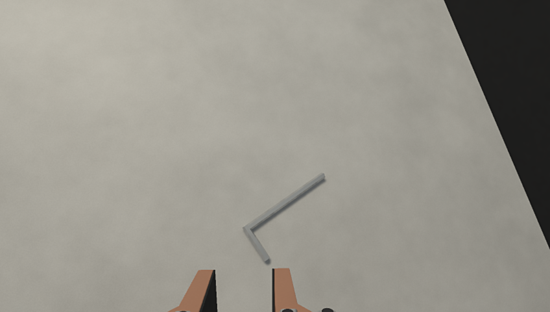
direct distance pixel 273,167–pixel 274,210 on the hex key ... 4cm
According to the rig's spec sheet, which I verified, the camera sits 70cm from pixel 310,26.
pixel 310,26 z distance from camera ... 70cm
